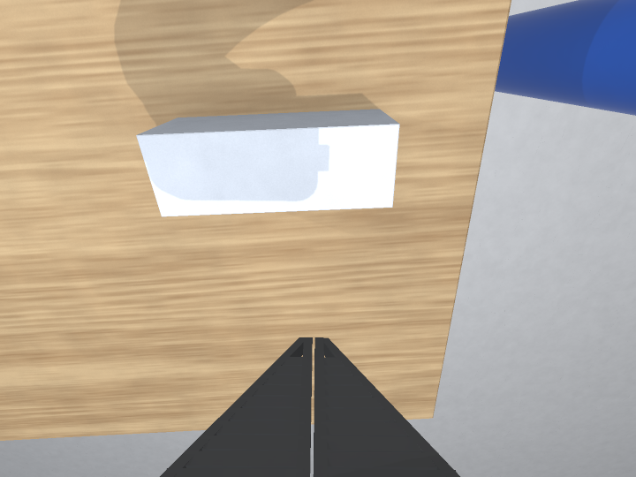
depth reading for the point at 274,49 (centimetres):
21.3
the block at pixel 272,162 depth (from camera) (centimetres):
18.7
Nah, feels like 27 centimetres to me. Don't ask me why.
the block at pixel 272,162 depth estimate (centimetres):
18.7
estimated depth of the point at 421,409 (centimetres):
41.5
